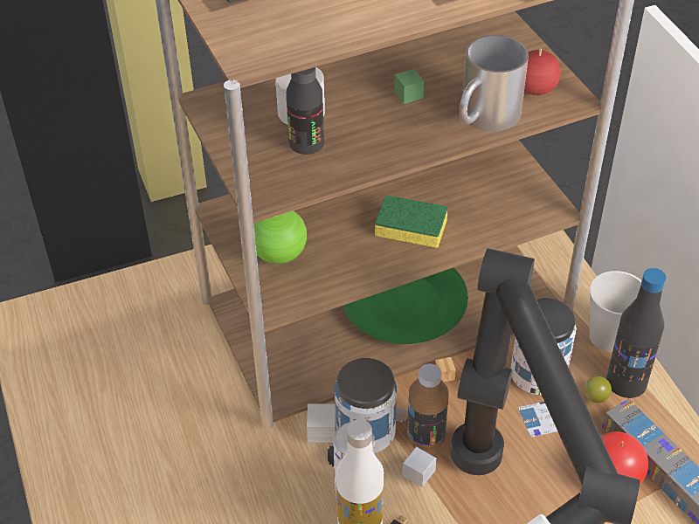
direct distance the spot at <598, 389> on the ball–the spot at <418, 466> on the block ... 1 foot
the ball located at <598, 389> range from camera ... 6 feet
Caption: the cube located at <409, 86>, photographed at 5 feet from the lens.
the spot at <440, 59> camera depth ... 5 feet
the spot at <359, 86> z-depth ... 5 feet
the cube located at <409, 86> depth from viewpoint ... 5 feet
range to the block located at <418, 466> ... 5 feet
